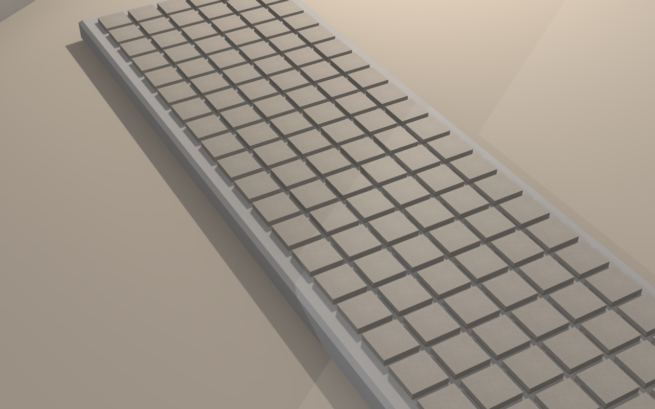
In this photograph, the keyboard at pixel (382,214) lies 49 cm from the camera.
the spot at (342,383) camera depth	42 cm
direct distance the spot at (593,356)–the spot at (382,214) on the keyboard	13 cm
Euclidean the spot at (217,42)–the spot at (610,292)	31 cm
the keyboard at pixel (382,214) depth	49 cm
